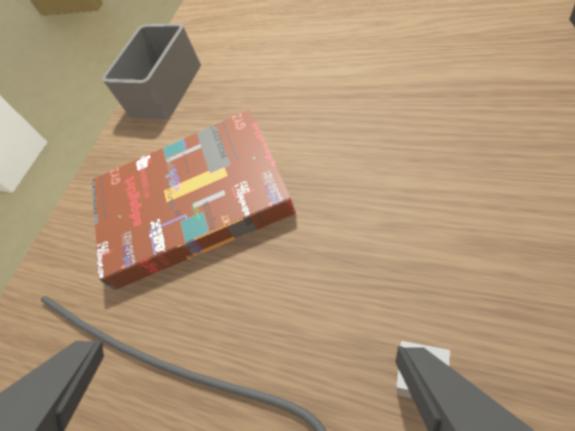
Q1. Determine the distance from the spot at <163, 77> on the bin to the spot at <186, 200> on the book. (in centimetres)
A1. about 17.3 centimetres

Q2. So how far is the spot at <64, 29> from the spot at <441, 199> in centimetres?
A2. about 263.6 centimetres

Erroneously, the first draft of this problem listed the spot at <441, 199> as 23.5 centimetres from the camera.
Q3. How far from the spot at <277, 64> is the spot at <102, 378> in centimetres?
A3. about 38.3 centimetres

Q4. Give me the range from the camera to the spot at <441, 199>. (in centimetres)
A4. about 35.1 centimetres

